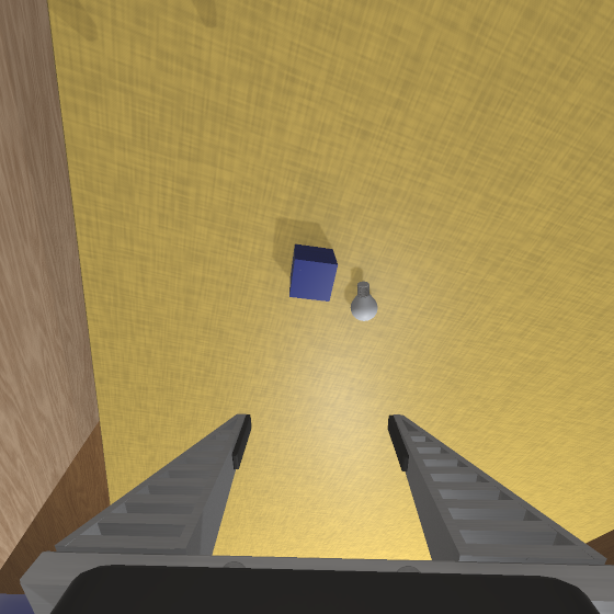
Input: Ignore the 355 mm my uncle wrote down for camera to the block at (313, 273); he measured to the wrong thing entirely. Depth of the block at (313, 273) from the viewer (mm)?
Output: It's about 241 mm away.
